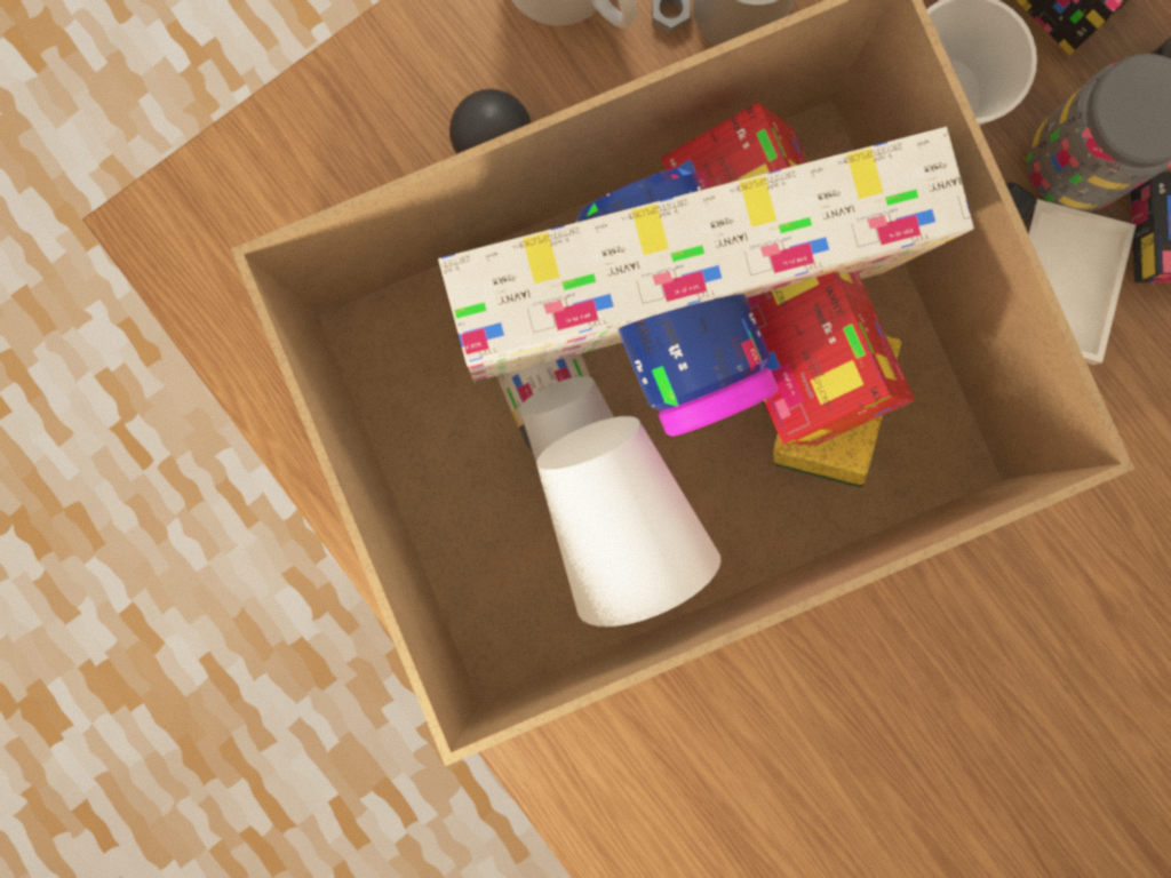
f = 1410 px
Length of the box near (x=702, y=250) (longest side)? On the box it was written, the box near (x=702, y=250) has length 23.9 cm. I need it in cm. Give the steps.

Physical size ≈ 23.9 cm (your figure)
No estimate is needed, so the answer is 23.9 cm.
